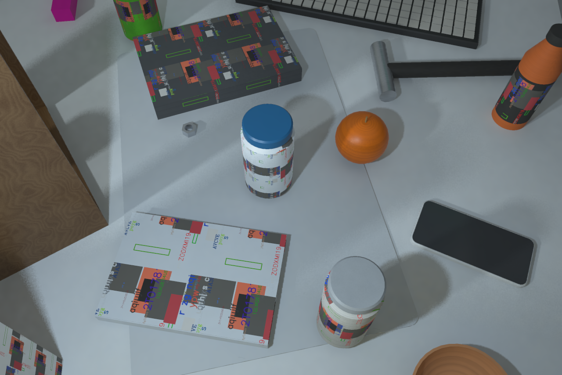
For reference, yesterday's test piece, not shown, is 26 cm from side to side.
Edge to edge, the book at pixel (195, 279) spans 14 cm.
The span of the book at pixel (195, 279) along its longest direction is 21 cm.
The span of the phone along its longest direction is 15 cm.
